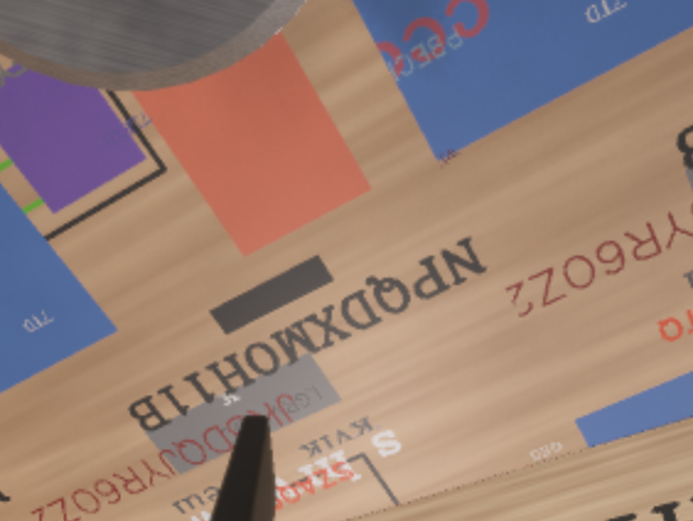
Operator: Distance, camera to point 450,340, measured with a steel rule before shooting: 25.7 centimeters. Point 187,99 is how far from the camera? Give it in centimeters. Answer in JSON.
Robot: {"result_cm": 22.6}
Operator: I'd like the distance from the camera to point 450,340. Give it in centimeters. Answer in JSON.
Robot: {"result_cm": 25.7}
